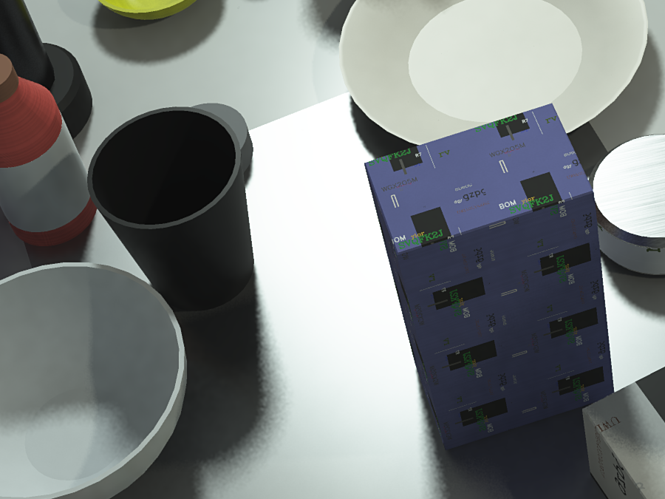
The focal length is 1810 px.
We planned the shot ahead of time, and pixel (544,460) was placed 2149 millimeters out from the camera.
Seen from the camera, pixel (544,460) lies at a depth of 2149 millimeters.
